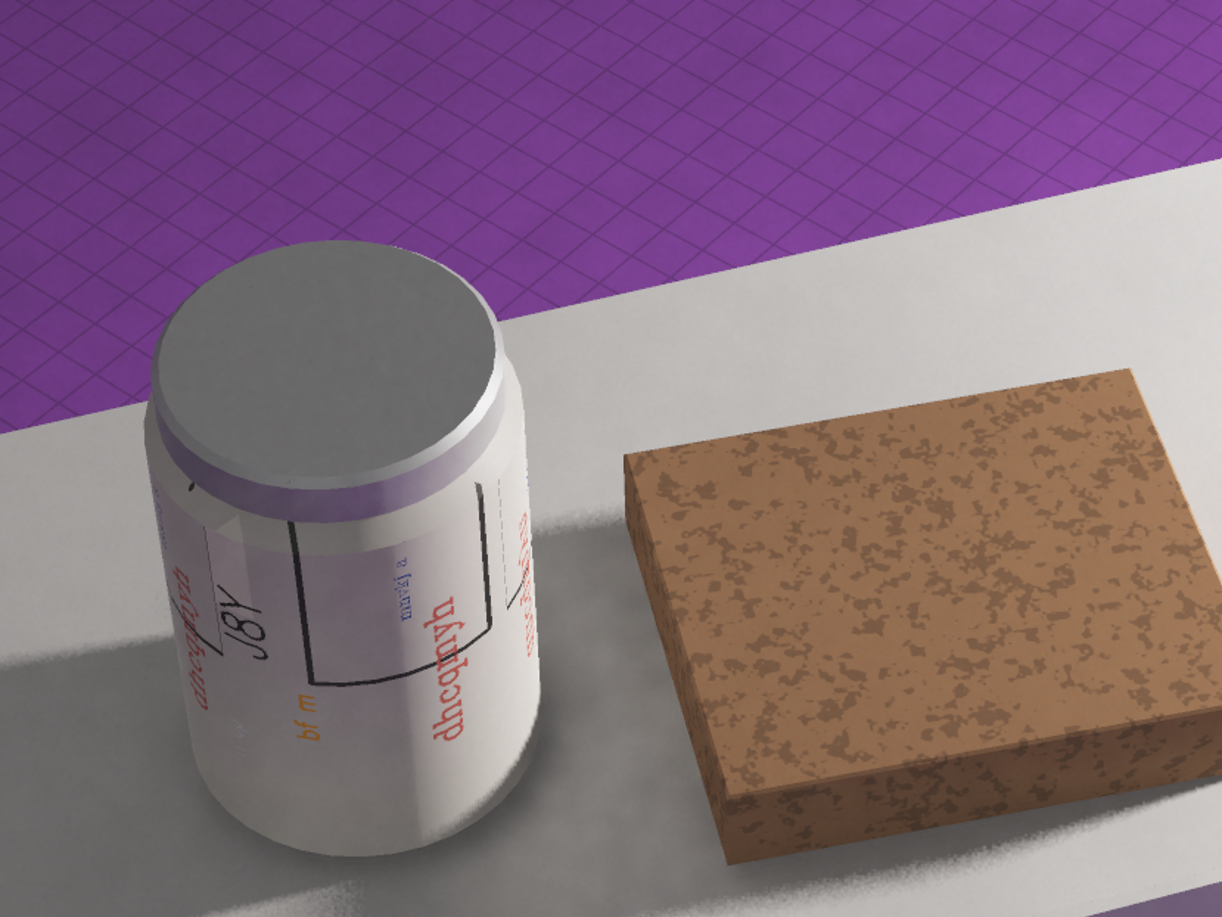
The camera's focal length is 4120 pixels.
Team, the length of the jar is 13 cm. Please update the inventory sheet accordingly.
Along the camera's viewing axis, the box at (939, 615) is 88.1 cm out.
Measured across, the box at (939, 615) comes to 11.9 cm.
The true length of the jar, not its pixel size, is 13 cm.
